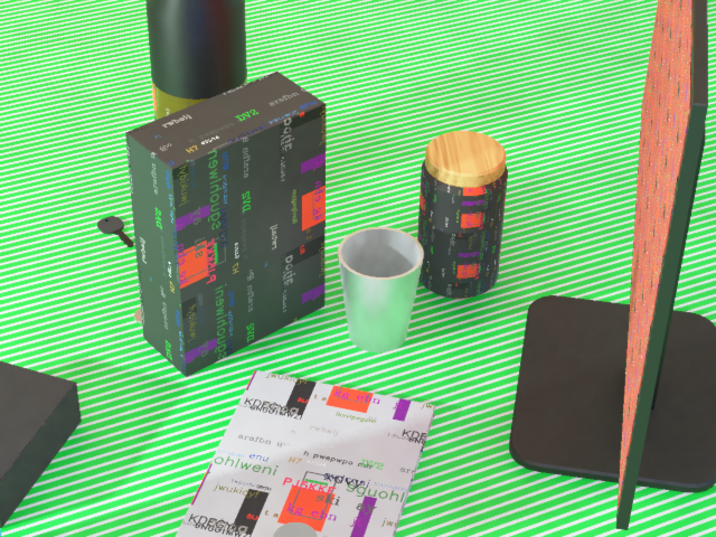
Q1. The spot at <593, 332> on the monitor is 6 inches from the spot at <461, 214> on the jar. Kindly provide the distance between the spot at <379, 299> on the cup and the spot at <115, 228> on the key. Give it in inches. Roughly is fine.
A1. 12 inches.

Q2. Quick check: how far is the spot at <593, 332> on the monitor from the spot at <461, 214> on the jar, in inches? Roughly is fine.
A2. 6 inches.

